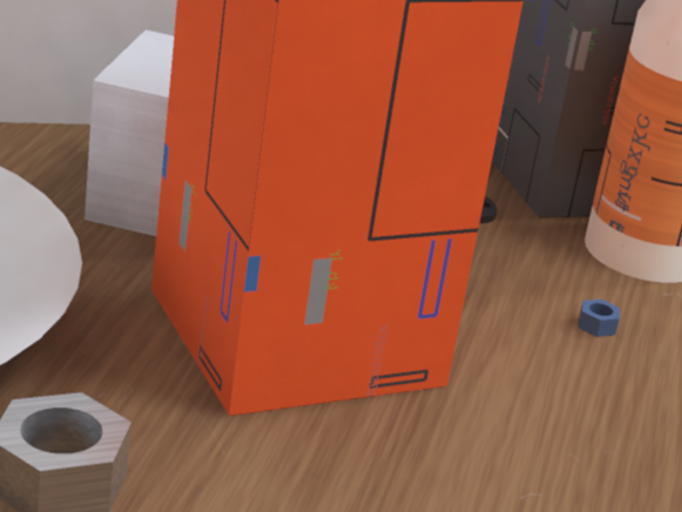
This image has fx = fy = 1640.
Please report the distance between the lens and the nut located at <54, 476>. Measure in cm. It's 41.7 cm away.
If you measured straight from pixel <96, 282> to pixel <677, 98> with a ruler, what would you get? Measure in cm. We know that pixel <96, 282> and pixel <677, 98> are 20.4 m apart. About 20.4 cm, going by the photo. Is 20.4 m a typo?
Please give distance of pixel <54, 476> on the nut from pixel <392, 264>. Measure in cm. I get 11.6 cm.
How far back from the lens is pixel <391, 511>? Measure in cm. It's roughly 44.6 cm from the lens.
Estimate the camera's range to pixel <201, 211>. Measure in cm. Depth: 48.1 cm.
